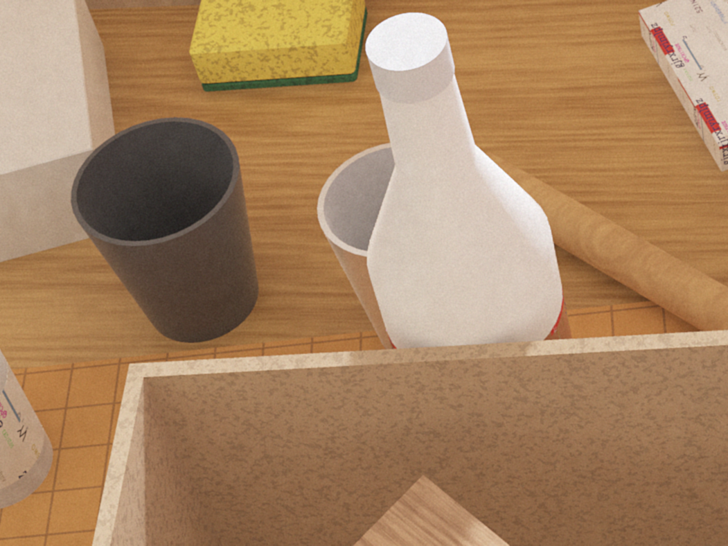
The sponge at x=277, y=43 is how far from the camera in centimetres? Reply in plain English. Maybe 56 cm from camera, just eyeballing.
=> Around 115 cm.
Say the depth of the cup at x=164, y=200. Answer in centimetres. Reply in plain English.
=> It's roughly 106.9 cm from the lens.
